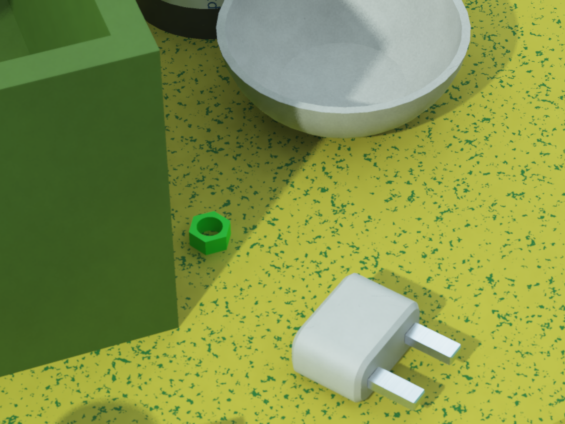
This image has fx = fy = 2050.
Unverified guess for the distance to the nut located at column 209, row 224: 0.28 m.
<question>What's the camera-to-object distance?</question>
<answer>It's 0.696 m away.</answer>
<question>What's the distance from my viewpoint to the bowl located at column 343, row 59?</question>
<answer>The camera is 0.753 m from the bowl located at column 343, row 59.</answer>
